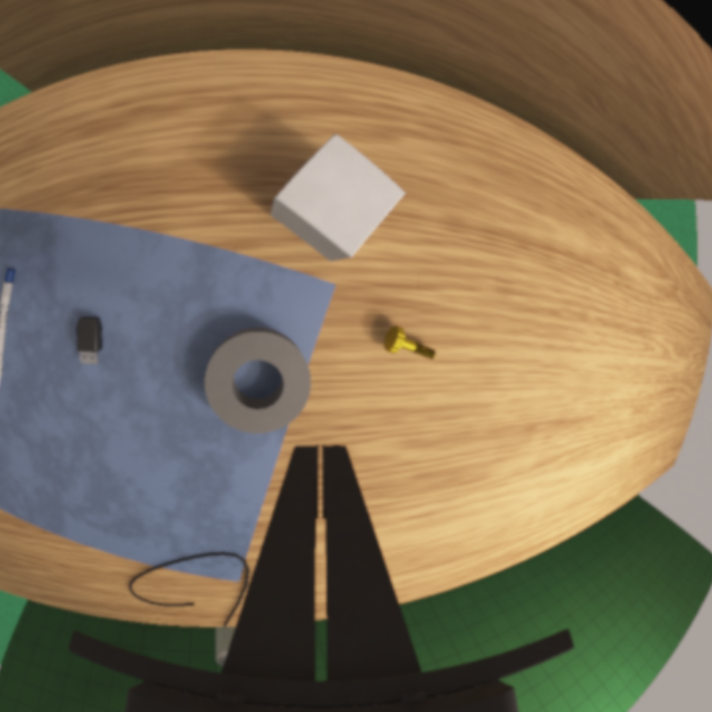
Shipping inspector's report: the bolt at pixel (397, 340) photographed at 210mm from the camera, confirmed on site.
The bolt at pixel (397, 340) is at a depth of 210mm.
